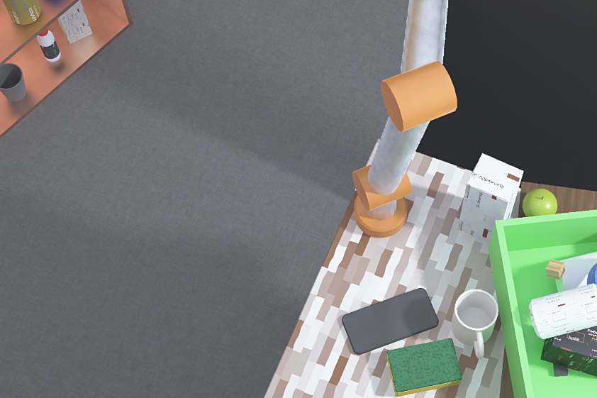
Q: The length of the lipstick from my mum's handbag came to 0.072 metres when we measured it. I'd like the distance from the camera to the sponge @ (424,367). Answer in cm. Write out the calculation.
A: True size ~ 11.5 cm
Edge pixels: (390, 374), (457, 360)
Size in pixels = sqrt((457 - 390)**2 + (374 - 360)**2) = 68 px
Focal length ~ 1190 px
Depth = focal length * true size / size in pixels = 1190 * 11.5 / 68 = 201.2 cm
